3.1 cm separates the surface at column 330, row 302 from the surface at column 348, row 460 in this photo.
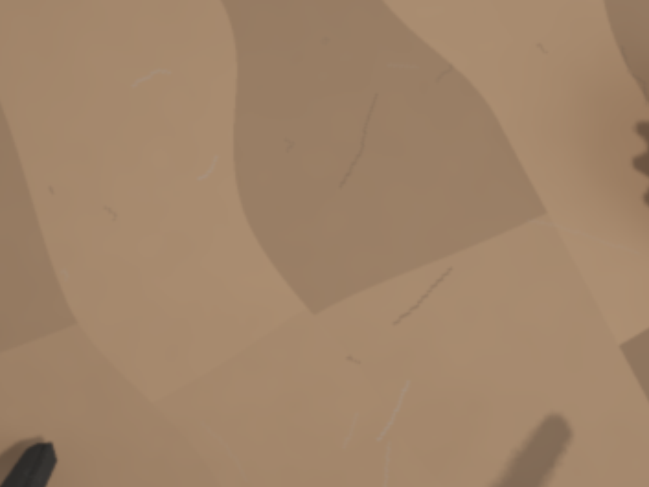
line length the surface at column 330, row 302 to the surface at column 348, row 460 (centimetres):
3.1
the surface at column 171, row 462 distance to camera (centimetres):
15.2
